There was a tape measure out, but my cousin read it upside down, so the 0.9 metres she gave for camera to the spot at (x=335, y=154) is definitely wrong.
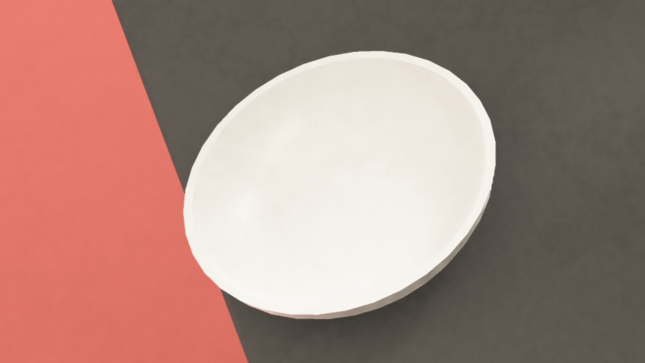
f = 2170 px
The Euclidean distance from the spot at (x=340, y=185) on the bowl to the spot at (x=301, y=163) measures 0.019 metres.
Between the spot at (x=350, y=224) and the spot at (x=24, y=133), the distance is 1.191 metres.
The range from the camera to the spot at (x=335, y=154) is 0.766 metres.
